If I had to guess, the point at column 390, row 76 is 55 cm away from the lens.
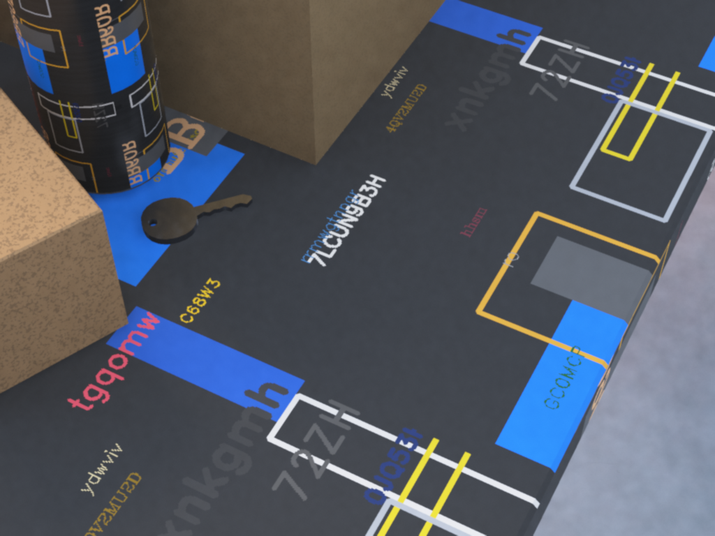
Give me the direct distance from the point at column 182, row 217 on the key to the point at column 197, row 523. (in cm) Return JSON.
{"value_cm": 14.5}
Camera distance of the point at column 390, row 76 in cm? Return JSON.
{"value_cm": 60.6}
